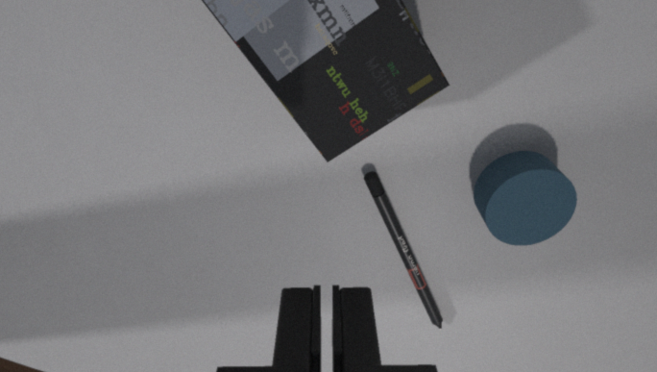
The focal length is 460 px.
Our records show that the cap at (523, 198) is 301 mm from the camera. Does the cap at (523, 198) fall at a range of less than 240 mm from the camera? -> no
